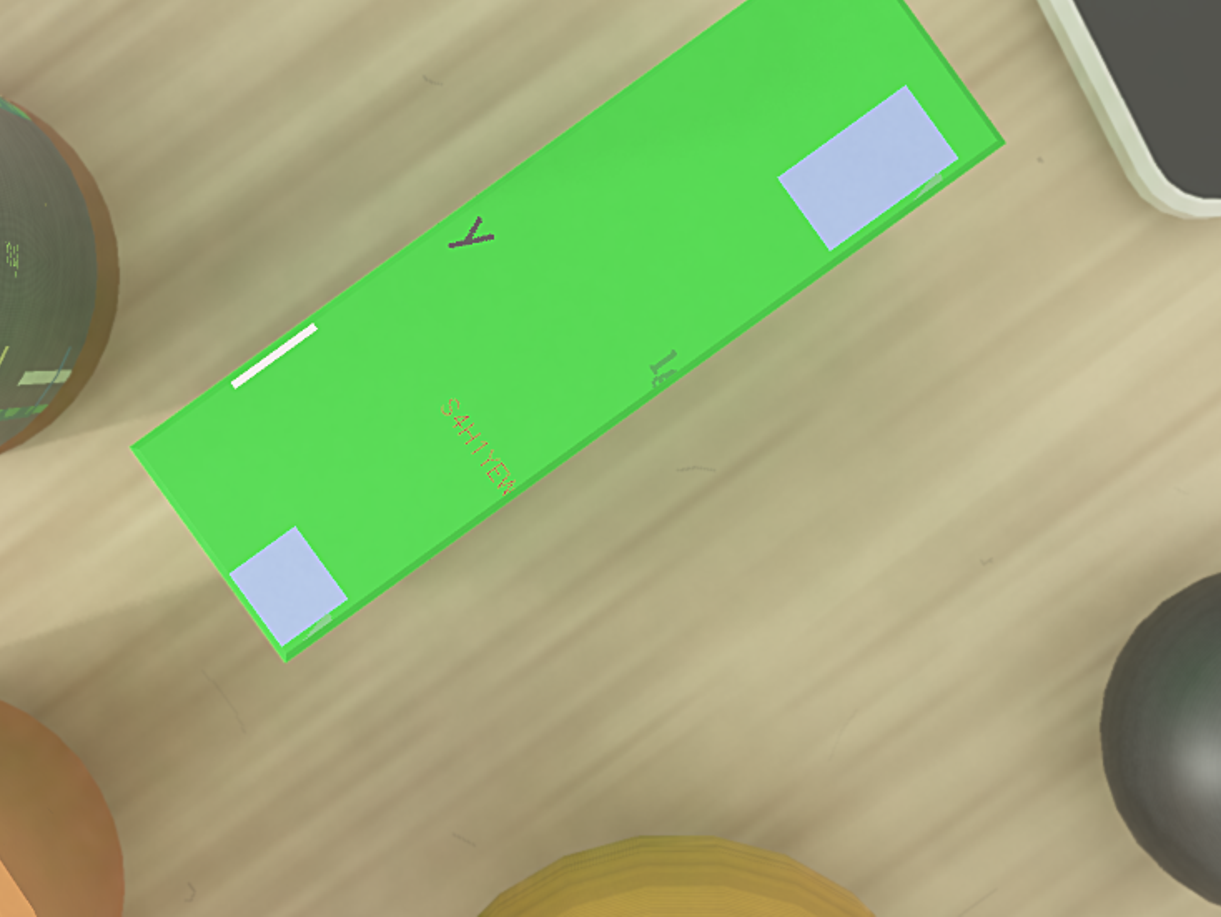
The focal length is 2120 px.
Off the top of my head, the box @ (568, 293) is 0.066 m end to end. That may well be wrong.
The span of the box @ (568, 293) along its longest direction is 0.085 m.
